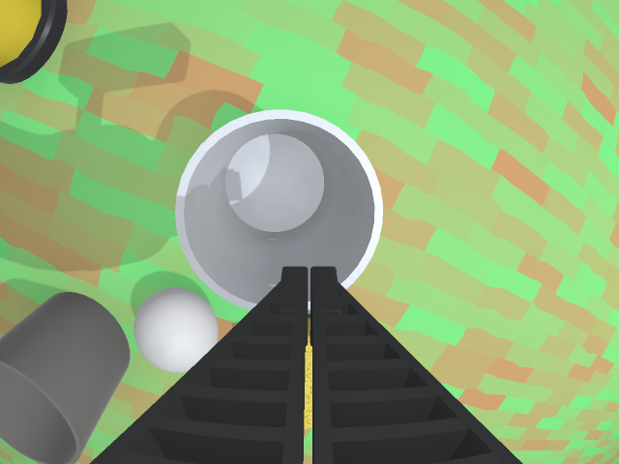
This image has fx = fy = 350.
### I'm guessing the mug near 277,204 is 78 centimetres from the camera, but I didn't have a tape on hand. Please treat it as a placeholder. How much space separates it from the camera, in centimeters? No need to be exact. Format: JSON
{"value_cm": 22}

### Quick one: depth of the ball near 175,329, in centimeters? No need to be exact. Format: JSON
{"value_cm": 19}

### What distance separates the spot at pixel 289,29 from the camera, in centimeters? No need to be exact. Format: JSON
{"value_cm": 20}

